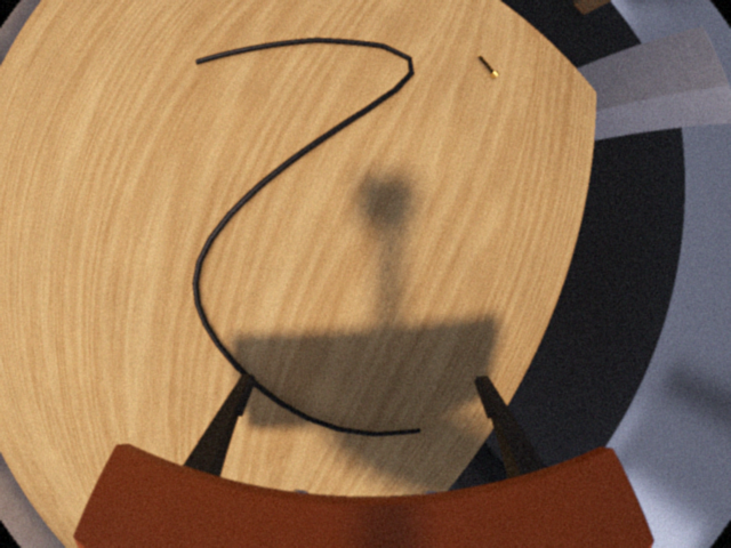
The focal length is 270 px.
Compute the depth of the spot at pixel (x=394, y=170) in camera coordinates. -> 0.15 metres
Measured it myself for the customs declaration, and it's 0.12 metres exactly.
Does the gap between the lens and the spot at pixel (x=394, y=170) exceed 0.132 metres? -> no
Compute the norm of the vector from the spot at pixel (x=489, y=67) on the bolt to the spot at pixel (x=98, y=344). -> 0.275 metres
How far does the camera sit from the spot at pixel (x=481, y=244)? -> 0.137 metres
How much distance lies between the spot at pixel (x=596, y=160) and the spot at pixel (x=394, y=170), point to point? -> 1.61 metres
